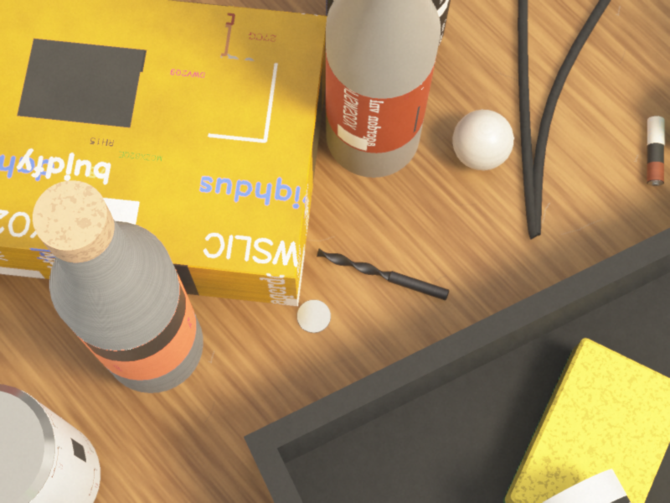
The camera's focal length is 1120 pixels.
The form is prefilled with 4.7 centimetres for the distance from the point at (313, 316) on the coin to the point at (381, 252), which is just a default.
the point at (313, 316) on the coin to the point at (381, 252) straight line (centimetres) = 5.9
